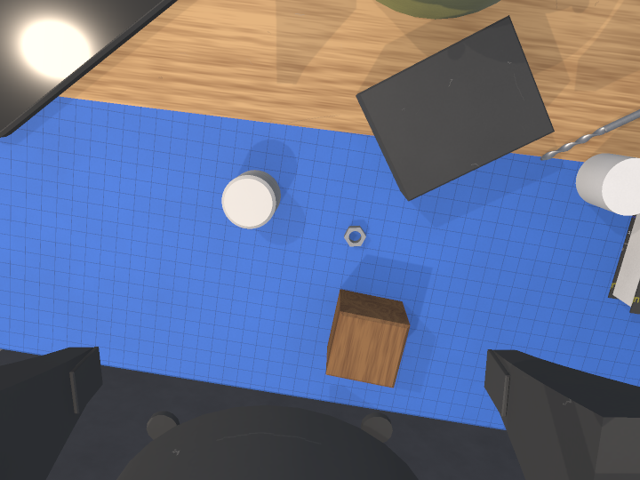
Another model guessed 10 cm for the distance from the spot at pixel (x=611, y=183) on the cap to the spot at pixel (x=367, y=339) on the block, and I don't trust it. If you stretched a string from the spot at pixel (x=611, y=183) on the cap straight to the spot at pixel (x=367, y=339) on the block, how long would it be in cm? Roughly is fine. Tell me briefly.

Somewhere around 13 cm.

